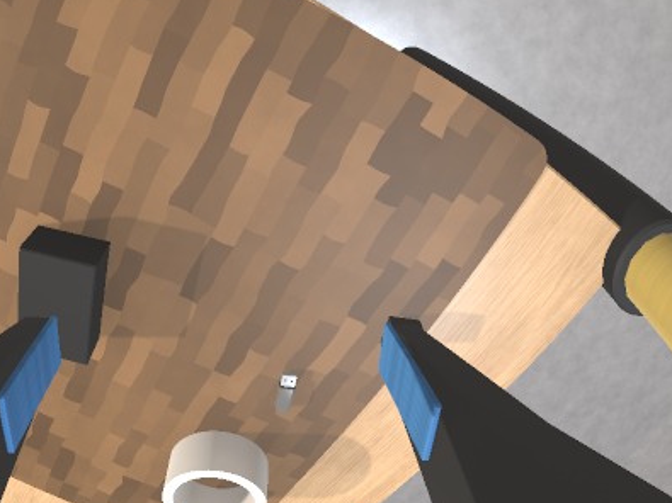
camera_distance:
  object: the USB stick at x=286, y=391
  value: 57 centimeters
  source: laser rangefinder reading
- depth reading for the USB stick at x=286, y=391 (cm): 57
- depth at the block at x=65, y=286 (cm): 45
